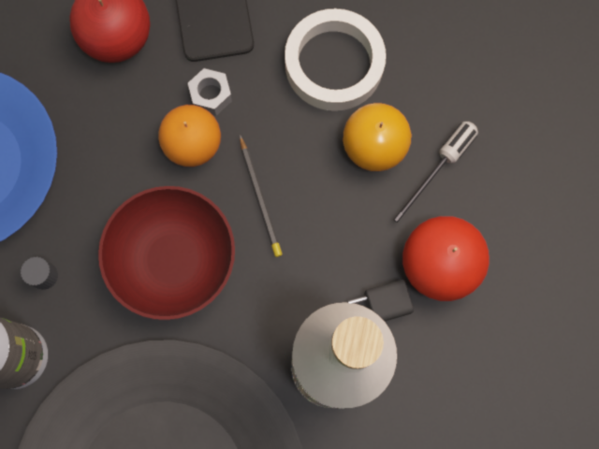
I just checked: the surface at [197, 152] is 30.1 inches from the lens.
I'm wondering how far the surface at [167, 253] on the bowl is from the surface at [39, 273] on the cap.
4.7 inches.
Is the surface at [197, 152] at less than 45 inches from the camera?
Yes.
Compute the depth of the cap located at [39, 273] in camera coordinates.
29.6 inches.
